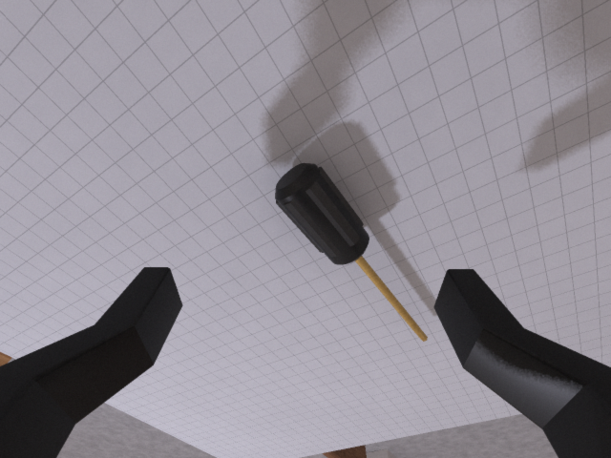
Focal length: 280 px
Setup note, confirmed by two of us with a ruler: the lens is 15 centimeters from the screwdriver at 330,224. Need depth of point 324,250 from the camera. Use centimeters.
Around 16.4 centimeters.
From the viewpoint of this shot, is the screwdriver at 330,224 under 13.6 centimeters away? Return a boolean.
False
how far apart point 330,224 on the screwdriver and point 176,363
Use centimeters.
Around 23.7 centimeters.
